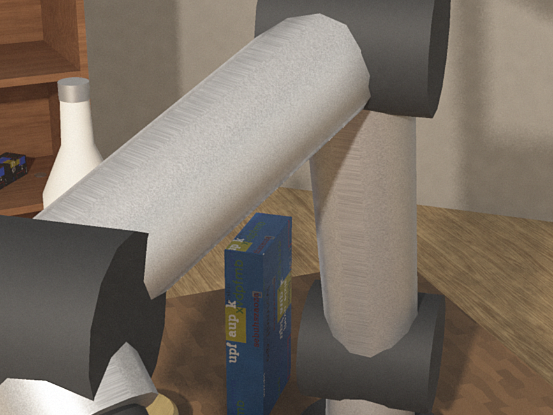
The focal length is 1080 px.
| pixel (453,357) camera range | 1159 mm |
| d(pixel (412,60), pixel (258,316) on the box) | 395 mm |
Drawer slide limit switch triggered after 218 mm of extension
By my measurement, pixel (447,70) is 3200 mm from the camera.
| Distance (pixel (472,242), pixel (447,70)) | 520 mm |
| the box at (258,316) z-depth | 995 mm |
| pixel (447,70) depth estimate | 3200 mm |
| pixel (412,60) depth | 666 mm |
